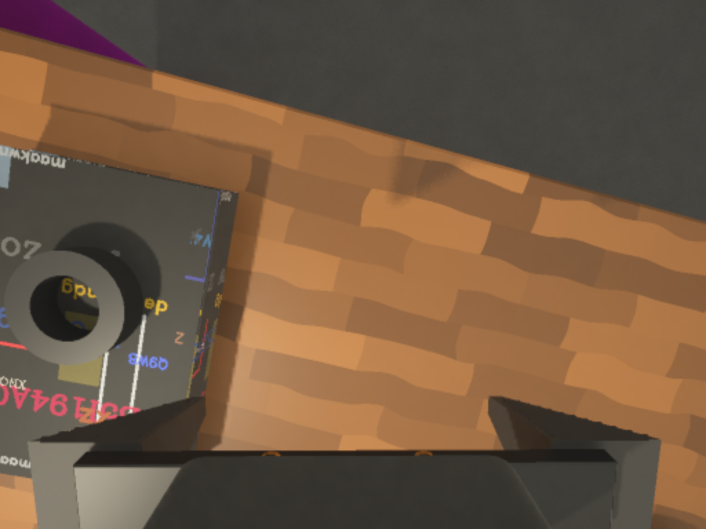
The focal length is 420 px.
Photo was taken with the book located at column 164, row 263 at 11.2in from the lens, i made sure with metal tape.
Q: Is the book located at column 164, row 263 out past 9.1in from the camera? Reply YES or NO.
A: YES
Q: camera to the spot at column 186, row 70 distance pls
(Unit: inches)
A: 44.4
